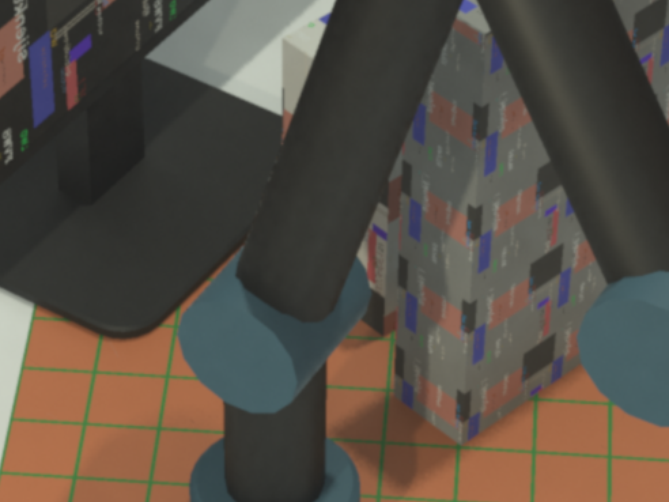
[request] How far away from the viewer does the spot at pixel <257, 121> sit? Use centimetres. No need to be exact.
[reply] 192 cm.
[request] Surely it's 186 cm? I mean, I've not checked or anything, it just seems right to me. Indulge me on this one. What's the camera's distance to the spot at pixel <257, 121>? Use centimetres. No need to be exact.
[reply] The spot at pixel <257, 121> sits about 192 cm away.
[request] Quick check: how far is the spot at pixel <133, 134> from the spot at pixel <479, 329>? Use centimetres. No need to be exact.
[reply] Approximately 30 cm.
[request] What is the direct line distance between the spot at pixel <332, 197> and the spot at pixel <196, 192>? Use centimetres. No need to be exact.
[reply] Looks like 41 cm.
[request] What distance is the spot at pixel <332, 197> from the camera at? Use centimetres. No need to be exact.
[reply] Its depth is about 146 cm.
